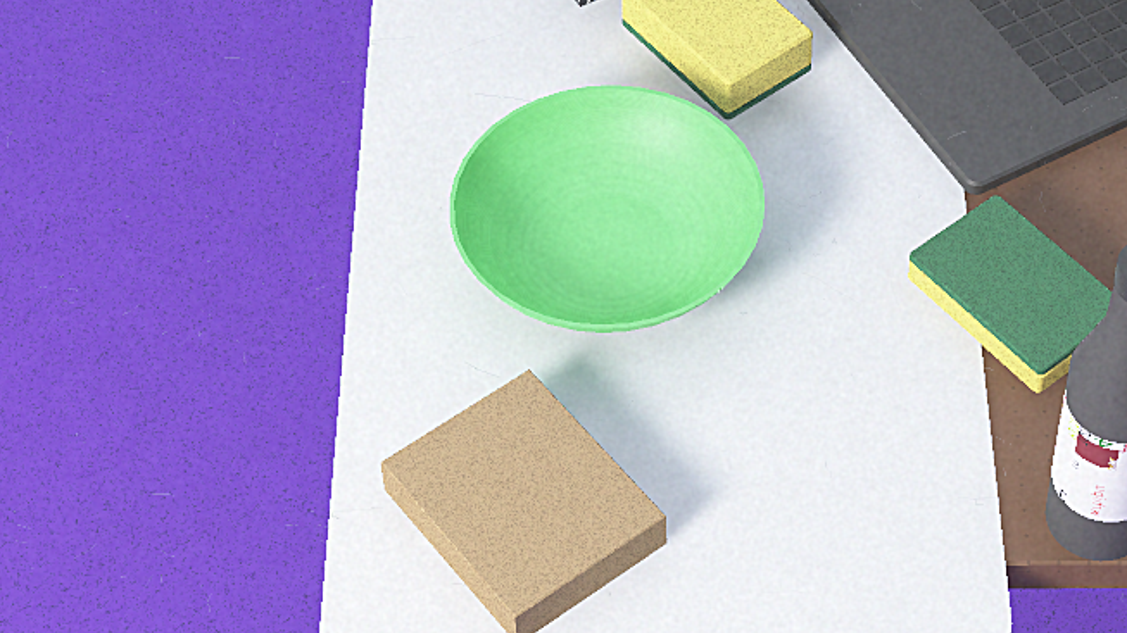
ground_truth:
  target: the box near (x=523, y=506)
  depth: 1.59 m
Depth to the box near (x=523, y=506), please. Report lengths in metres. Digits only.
1.59
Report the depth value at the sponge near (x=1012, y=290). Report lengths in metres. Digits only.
1.71
